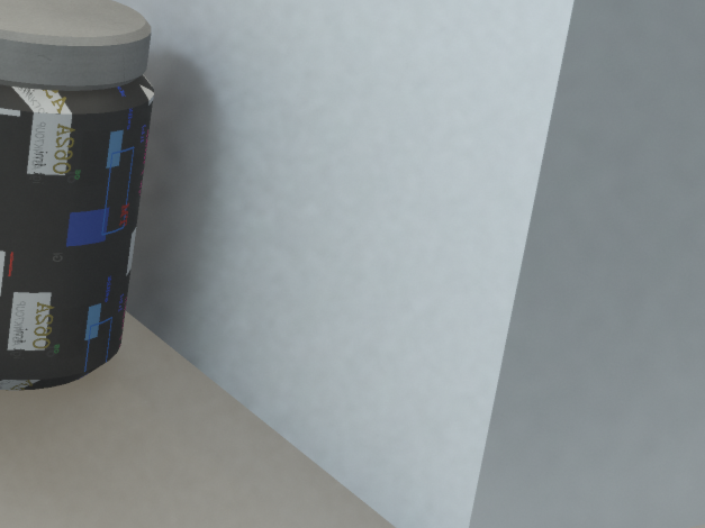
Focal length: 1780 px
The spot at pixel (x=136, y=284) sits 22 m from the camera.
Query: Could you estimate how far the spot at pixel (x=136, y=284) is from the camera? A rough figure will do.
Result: 22 m can't be right. It looks like about 22 in.
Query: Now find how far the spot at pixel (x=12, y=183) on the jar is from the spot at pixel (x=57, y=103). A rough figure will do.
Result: 1 in
